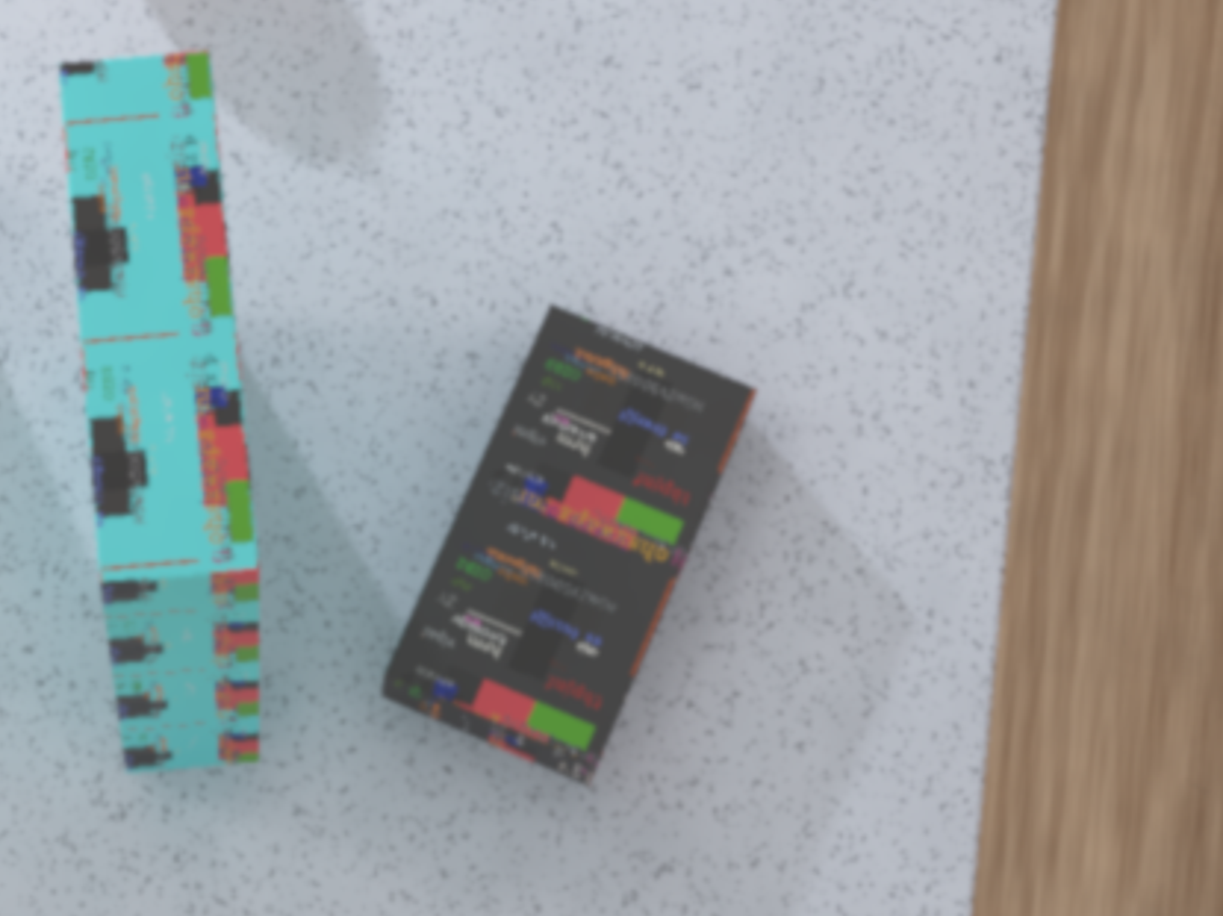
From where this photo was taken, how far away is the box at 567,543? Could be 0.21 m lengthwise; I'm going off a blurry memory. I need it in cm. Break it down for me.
Physical size ≈ 17.5 cm
Edge pixels: (483, 738), (651, 345)
Apparent size = sqrt((651 - 483)^2 + (738 - 345)^2) = 427 px
Focal length ≈ 4080 px
Depth = focal length * physical size / apparent size = 4080 * 17.5 / 427 = 167.2 cm
